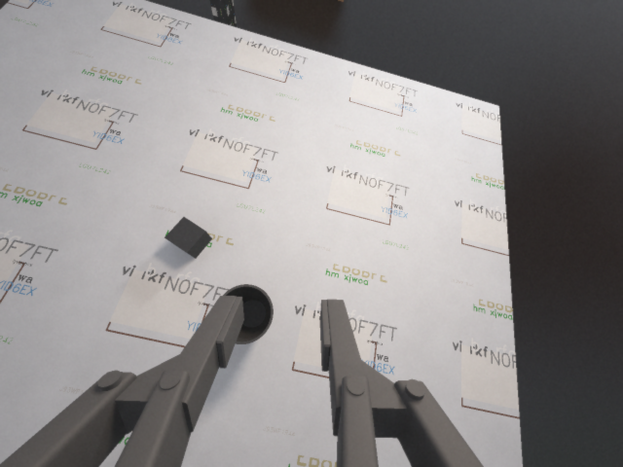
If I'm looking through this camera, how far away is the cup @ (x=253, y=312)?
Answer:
Depth: 400 millimetres.
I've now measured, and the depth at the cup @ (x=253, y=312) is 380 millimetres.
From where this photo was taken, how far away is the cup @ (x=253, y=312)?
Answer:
It's 380 millimetres away.
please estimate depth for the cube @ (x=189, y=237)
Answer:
365 millimetres.
